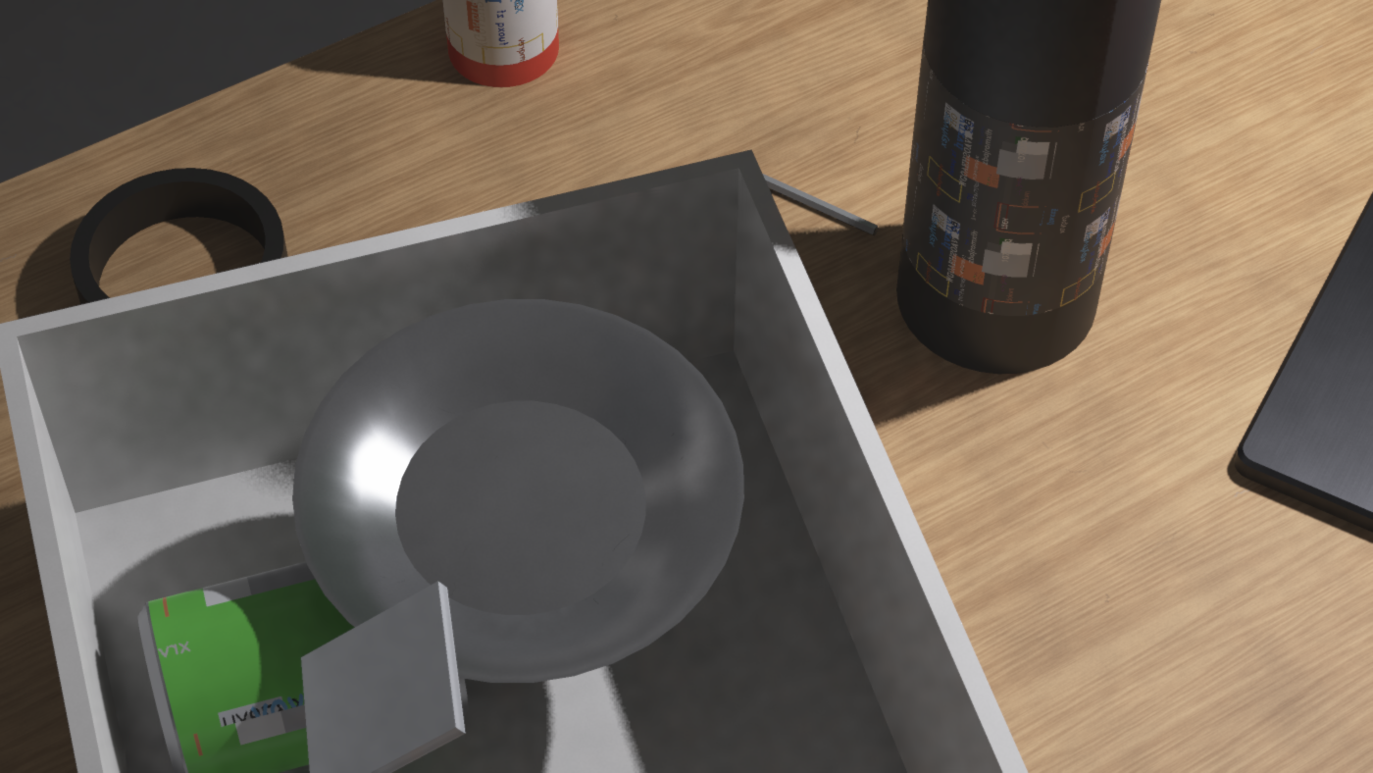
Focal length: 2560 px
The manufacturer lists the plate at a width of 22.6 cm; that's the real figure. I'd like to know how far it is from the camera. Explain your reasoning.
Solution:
Actual span: about 22.6 cm, as given
Edge pixels: (327, 393), (713, 582)
Apparent span = sqrt((713 - 327)^2 + (582 - 393)^2) = 430 px
Distance = focal length * actual span / apparent span = 2560 * 22.6 / 430 = 134.5 cm
